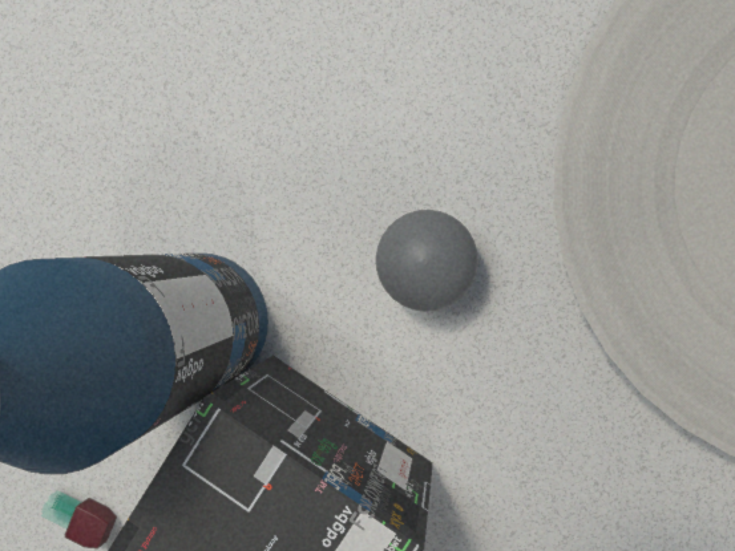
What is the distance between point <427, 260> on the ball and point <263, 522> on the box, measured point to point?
About 11.2 centimetres.
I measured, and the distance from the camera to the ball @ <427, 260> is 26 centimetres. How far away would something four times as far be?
Going by the figure you gave, it's 104 centimetres.
